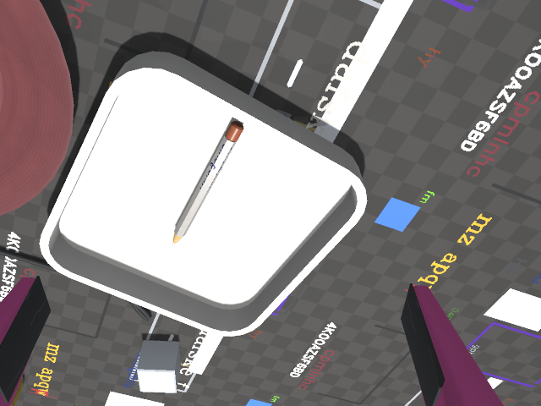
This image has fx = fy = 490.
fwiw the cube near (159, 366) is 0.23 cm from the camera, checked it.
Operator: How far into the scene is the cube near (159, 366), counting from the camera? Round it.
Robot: That 0.23 cm doesn't fit this picture. I'd estimate 39 cm.
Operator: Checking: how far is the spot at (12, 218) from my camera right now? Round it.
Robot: 33 cm
